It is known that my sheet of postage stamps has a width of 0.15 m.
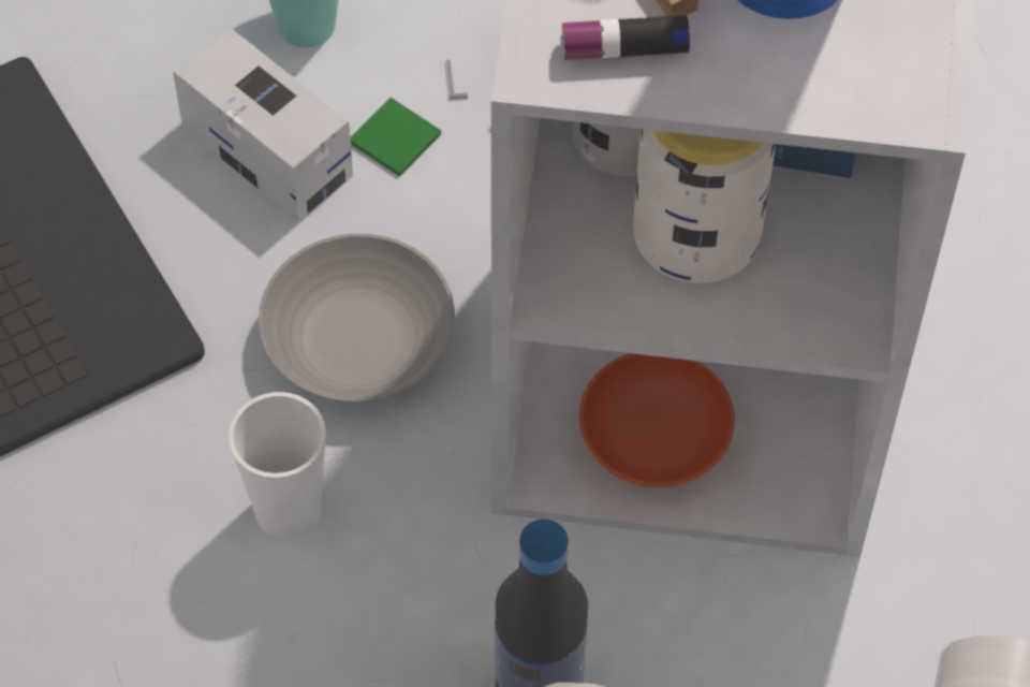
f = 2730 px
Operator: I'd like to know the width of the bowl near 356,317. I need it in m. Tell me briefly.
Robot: Probably around 0.14 m.
